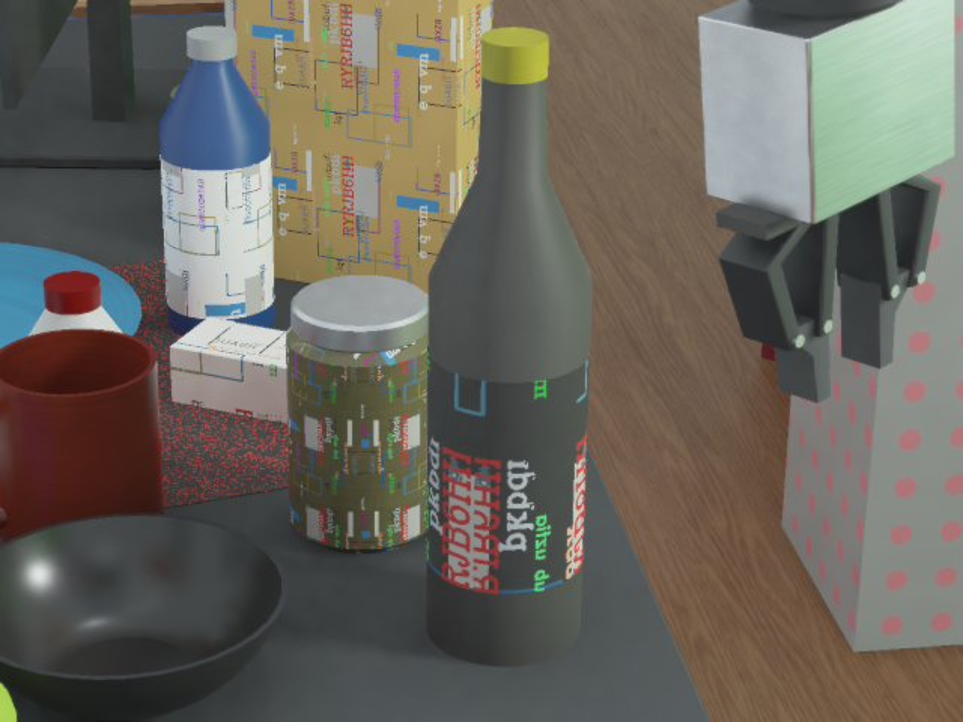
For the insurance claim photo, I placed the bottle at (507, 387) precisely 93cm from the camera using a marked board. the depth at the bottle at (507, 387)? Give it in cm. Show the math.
Distance from the camera = 93.0 cm (given)
There's nothing to calculate: the depth is 93.0 cm.
